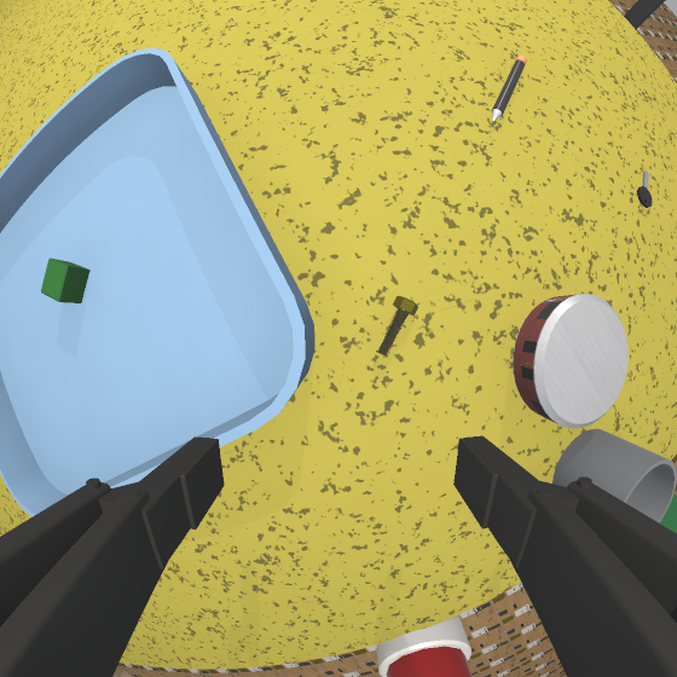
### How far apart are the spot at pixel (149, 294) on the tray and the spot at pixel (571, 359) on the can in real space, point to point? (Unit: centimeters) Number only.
27

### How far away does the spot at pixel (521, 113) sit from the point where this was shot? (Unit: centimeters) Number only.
18.5

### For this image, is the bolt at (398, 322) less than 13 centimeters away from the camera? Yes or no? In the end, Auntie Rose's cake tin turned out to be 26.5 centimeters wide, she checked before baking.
No

